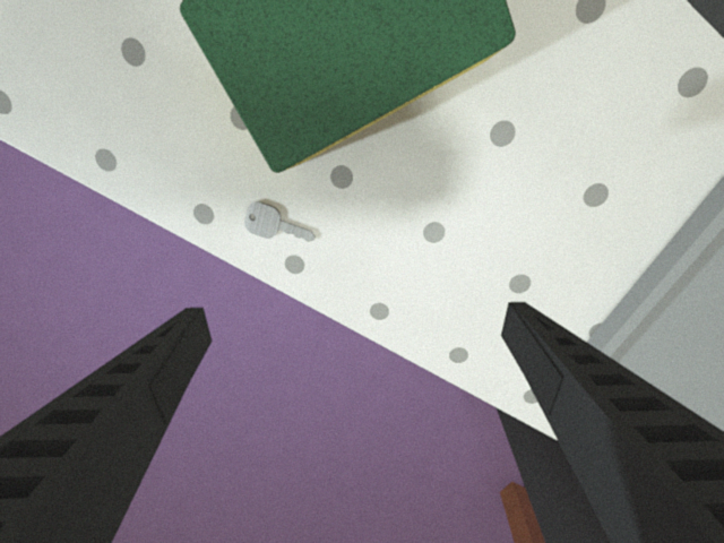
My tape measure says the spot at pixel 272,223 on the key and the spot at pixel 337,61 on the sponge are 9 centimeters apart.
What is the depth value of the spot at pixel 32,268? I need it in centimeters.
106.1 cm
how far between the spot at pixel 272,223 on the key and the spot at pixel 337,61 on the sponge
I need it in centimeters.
9 cm
